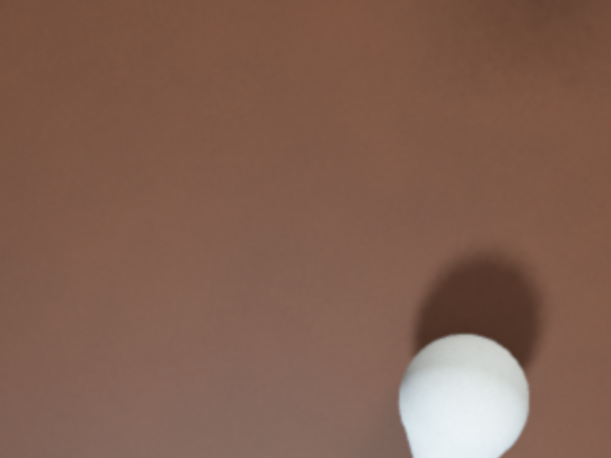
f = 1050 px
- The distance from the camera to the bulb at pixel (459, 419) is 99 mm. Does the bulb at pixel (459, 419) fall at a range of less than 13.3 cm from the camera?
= Yes.
